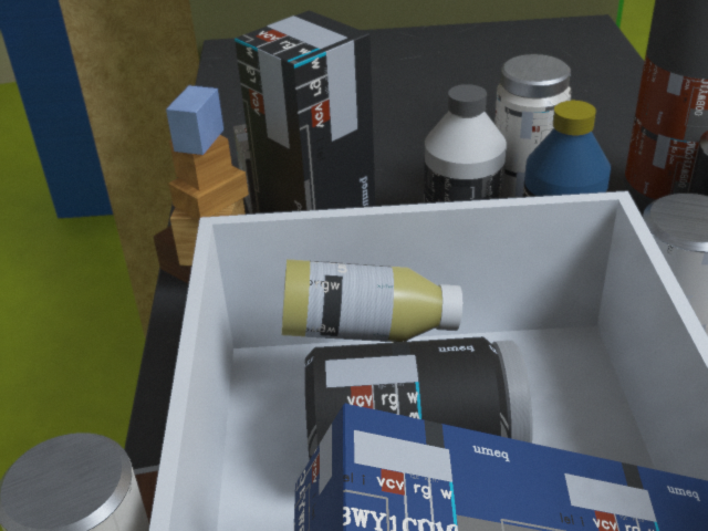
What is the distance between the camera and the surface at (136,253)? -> 1.647 metres
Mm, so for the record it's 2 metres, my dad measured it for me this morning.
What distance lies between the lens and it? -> 2 metres
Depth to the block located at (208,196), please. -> 0.806 metres
